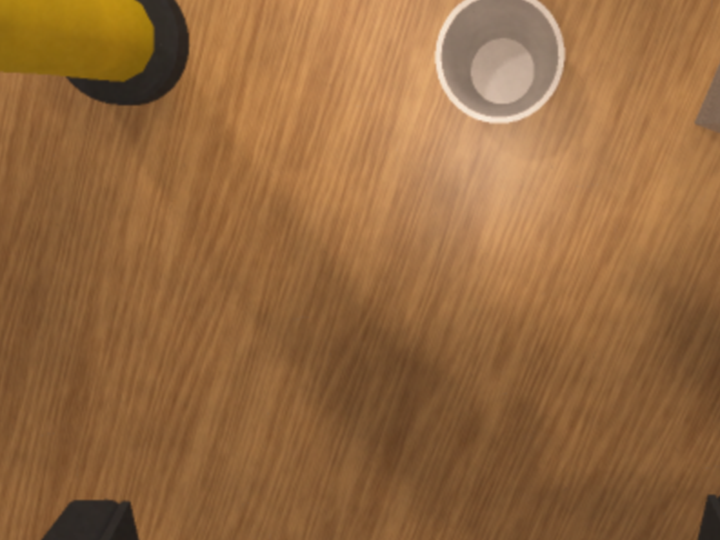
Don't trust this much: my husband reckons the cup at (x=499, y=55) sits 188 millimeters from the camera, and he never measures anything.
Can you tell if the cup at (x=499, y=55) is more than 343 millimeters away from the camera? yes
